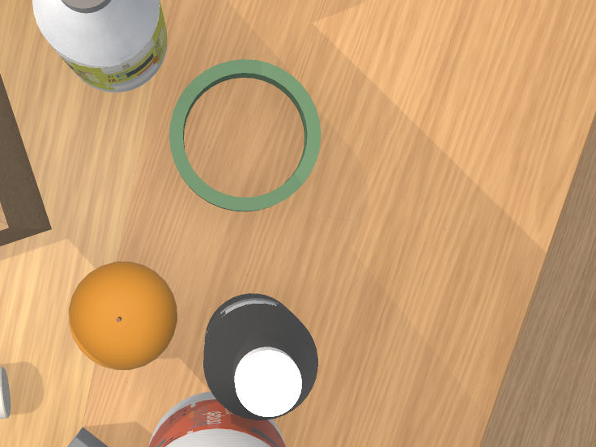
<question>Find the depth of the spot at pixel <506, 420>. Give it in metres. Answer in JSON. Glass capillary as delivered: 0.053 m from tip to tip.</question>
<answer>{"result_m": 1.589}</answer>
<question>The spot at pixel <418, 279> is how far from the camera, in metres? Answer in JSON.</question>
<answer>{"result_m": 0.81}</answer>
